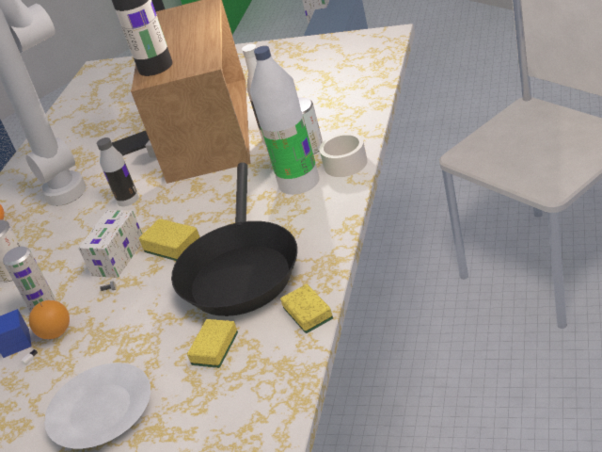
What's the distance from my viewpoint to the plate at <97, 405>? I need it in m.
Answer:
1.53 meters
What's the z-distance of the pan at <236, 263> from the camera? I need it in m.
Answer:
1.74 meters
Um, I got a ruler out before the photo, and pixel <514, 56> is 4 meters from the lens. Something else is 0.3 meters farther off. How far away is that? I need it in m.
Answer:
4.3 meters
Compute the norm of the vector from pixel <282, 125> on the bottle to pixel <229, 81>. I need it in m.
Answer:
0.58 meters
